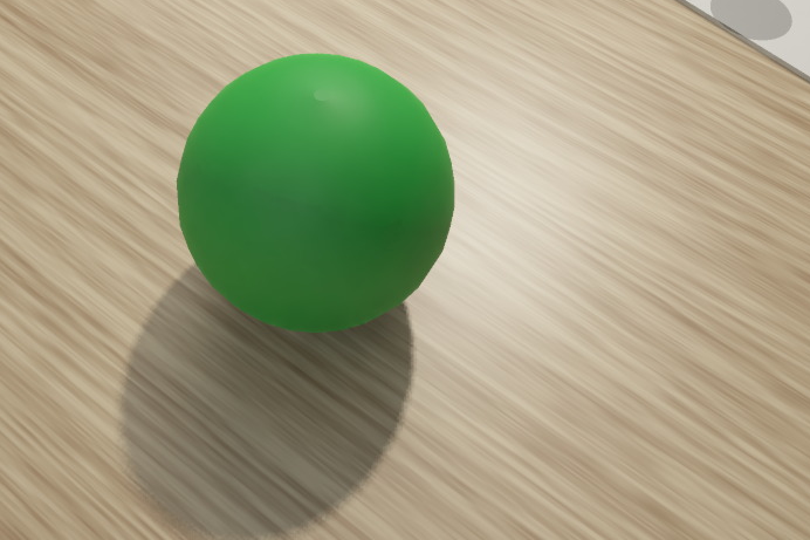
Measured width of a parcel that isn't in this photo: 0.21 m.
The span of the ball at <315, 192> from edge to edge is 0.054 m.
